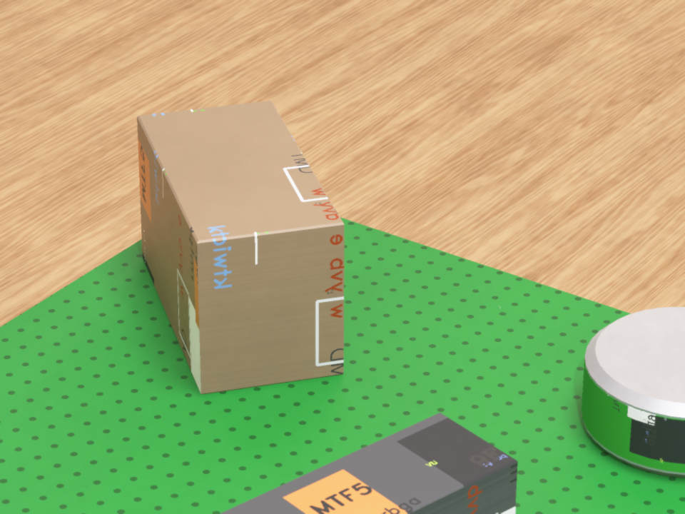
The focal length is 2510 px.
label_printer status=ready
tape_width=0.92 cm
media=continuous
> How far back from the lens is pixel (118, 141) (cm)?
269.6
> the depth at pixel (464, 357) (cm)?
109.1
